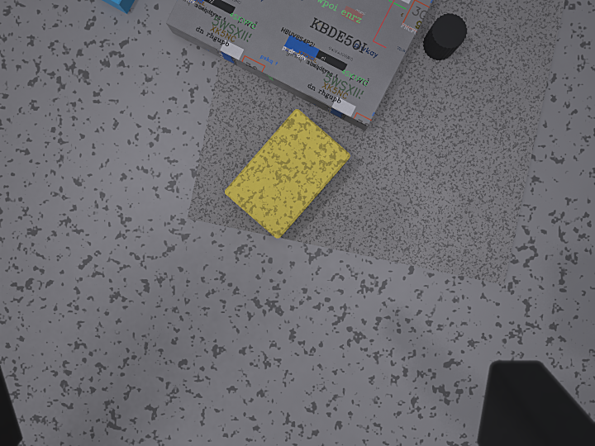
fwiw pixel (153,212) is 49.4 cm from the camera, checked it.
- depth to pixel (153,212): 49.4 cm
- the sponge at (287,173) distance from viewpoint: 44.5 cm
